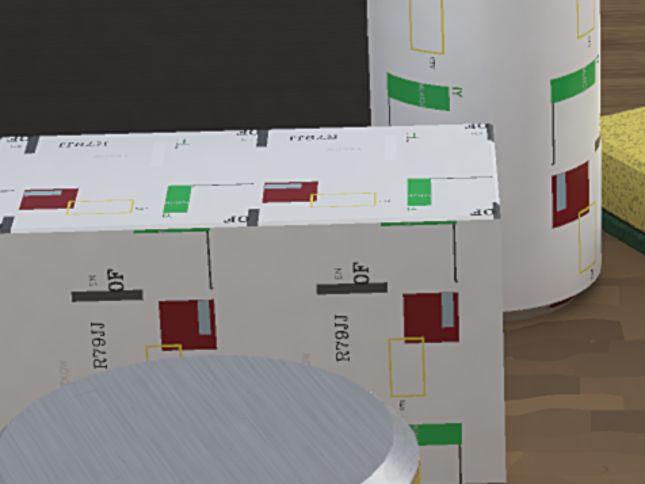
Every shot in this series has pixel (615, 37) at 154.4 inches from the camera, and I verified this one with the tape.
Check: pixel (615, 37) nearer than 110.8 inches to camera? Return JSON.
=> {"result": false}
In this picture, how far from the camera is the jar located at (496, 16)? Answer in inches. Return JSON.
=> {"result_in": 32.9}
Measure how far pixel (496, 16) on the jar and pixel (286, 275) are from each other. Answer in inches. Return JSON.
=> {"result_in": 4.7}
